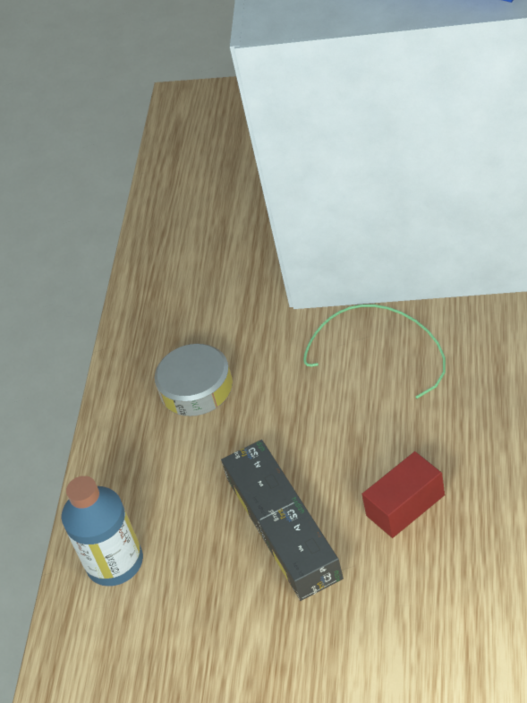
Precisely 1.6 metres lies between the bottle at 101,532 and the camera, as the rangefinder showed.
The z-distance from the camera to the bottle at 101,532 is 1.6 metres.
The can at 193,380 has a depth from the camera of 1.8 metres.
